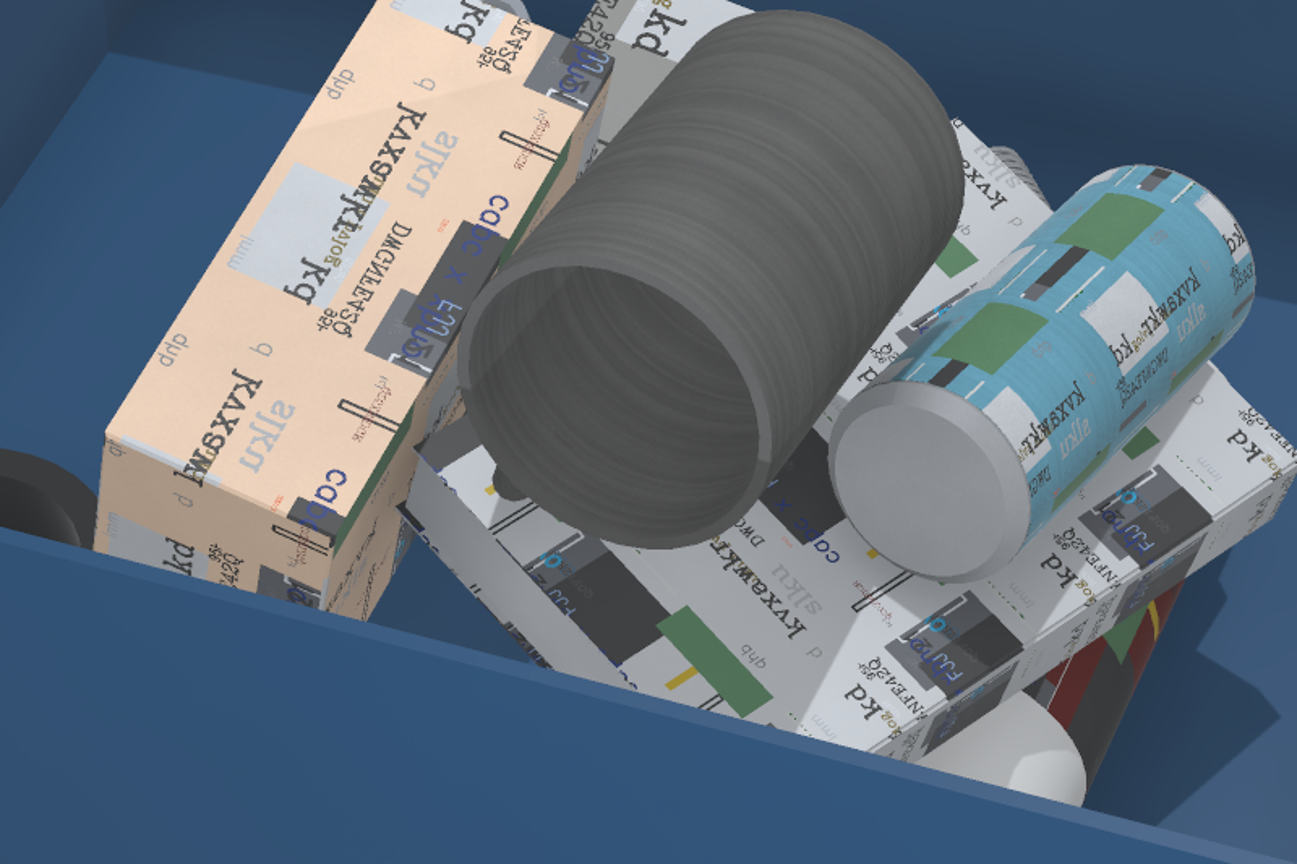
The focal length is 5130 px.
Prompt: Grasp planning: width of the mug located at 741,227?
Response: 7.5 cm.

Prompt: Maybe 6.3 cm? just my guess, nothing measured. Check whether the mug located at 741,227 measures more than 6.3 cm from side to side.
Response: Yes.

